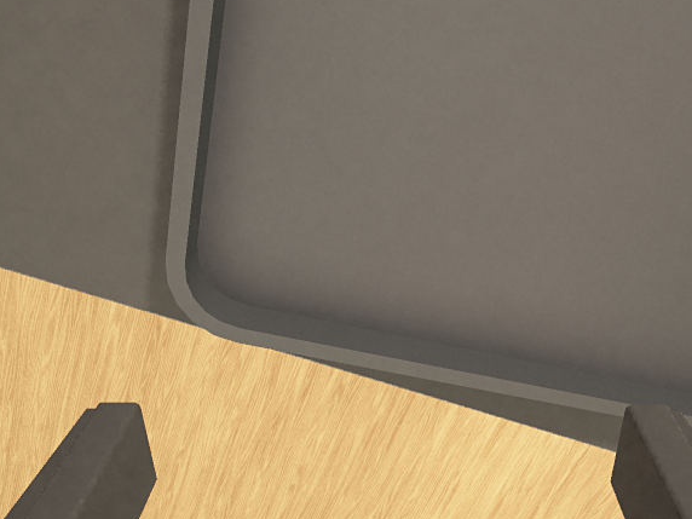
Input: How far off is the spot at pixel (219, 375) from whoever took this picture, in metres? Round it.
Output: 1.26 m
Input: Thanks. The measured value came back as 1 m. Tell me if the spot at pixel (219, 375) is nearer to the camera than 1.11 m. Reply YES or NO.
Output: YES
